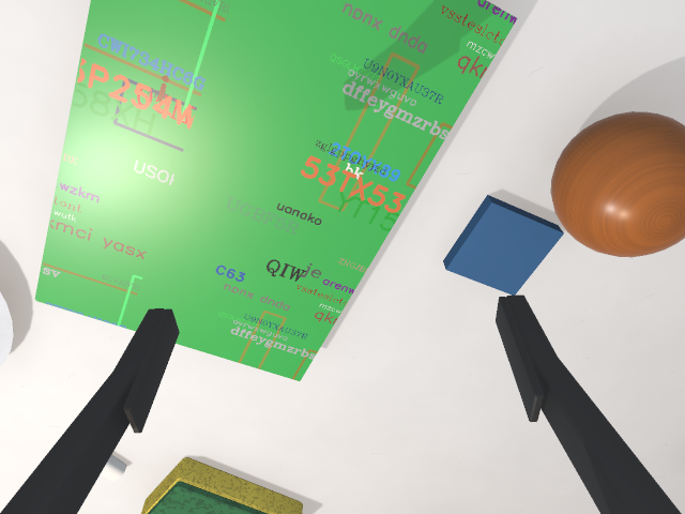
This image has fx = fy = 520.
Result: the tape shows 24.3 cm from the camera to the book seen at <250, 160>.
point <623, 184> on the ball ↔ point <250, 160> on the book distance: 16.1 cm
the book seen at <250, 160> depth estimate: 24.3 cm
